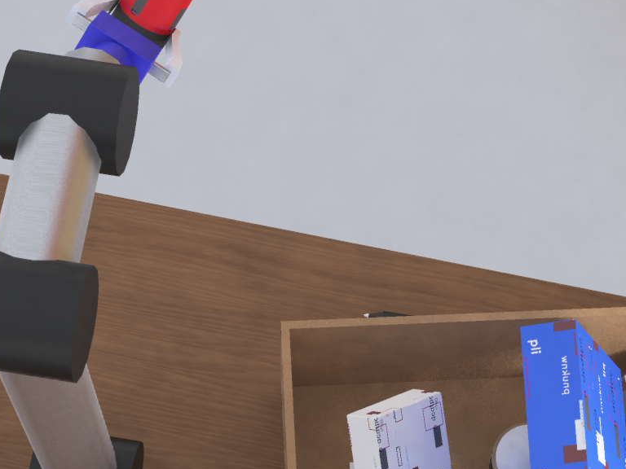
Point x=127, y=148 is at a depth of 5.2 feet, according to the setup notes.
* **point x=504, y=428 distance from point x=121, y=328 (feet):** 1.4
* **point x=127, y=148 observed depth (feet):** 5.2
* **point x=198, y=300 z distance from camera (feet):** 6.8
